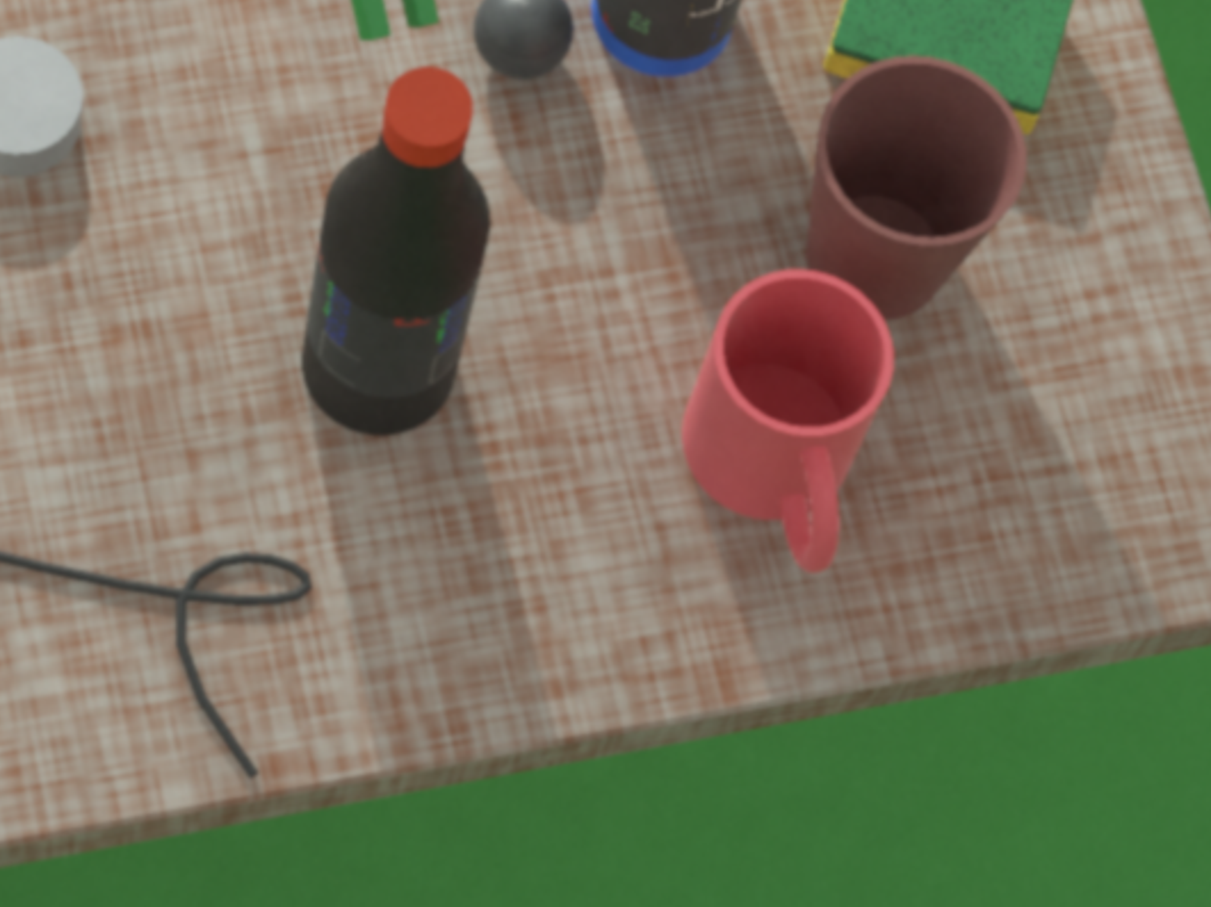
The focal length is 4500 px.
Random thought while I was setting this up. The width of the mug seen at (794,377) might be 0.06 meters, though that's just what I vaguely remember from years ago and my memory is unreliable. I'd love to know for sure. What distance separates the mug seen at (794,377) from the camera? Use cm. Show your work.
Real size: about 6.4 cm
Edge pixels: (696, 385), (864, 438)
Size in pixels = sqrt((864 - 696)^2 + (438 - 385)^2) = 176 px
Depth = focal length * real size / size in pixels = 4500 * 6.4 / 176 = 163.6 cm
